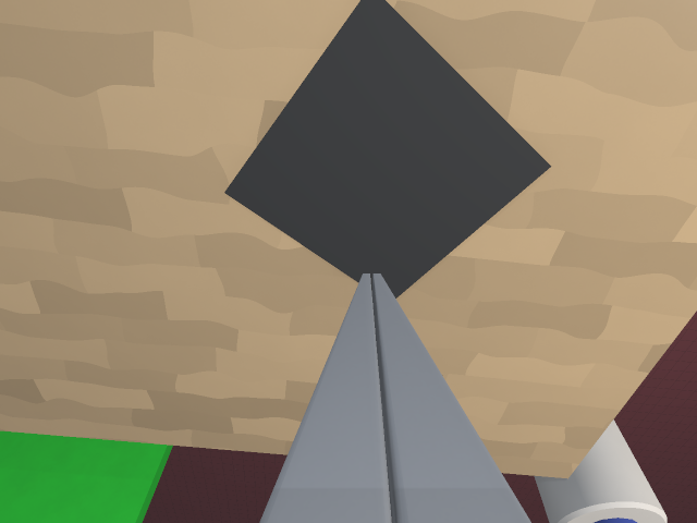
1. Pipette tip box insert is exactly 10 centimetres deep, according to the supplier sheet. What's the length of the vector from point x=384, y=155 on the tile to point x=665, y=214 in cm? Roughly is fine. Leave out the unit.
14
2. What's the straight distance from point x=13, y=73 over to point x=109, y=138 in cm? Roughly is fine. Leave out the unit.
4
